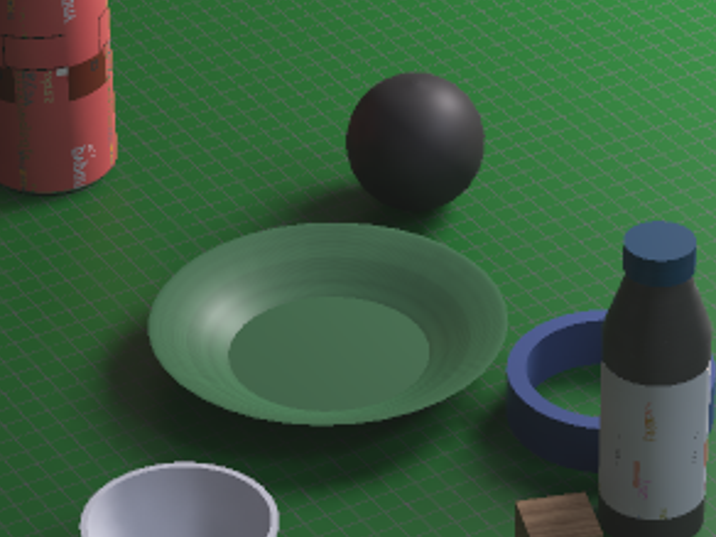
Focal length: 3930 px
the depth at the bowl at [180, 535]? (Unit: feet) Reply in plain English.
It's 5.5 ft away.
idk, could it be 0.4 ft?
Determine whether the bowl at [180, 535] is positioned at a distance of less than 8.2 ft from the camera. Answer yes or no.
yes
